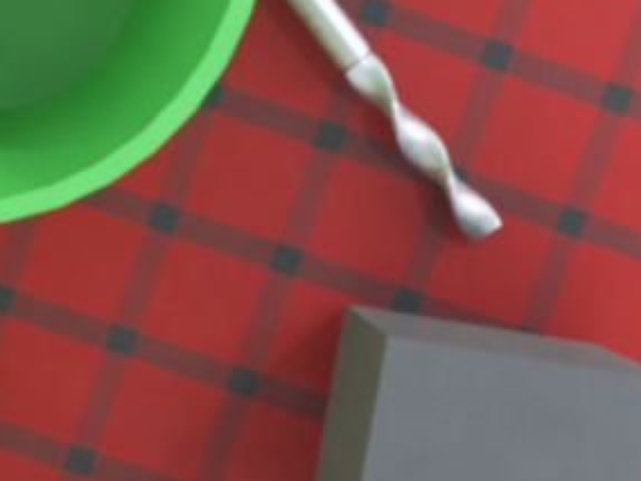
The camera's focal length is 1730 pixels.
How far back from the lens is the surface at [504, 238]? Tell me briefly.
In camera coordinates, the surface at [504, 238] has a depth of 32.6 centimeters.
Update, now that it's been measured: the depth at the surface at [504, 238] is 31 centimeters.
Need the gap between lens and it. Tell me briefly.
The camera sees the surface at [504, 238] at a depth of 31 centimeters.
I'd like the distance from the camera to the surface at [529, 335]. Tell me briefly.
The camera sees the surface at [529, 335] at a depth of 30.8 centimeters.
